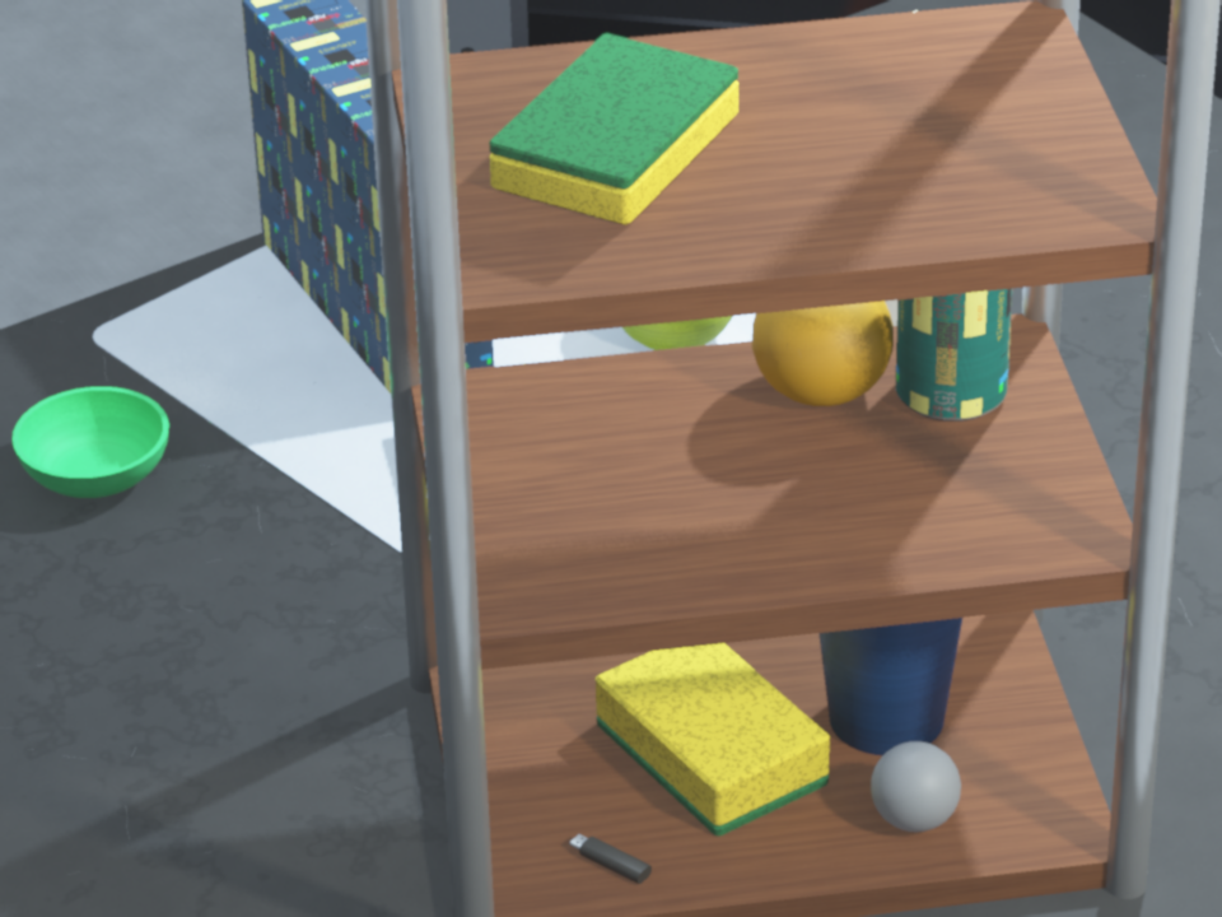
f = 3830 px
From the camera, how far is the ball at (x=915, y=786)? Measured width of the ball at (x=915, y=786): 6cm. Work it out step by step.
Actual size = 6.0 cm (your figure)
Opposite edges: (871, 786), (960, 786)
Apparent size = 960 - 871 = 89 px
Depth = focal length * actual size / apparent size = 3830 * 6.0 / 89 = 258.2 cm
